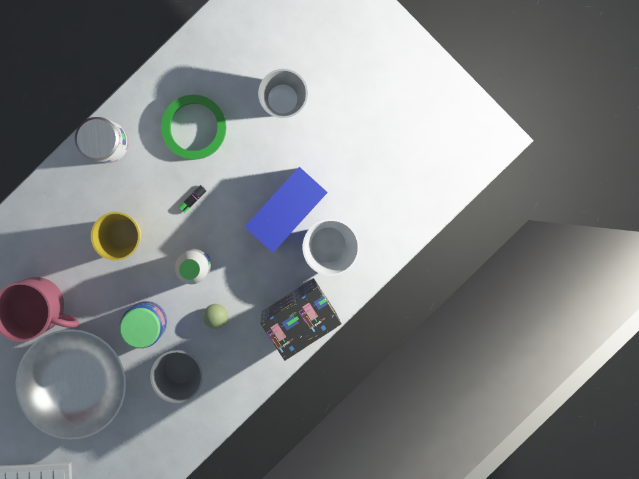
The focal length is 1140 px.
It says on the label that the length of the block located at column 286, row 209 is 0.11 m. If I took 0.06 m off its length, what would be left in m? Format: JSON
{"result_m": 0.05}

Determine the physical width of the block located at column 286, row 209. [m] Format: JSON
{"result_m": 0.05}

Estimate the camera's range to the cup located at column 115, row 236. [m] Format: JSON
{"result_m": 1.63}

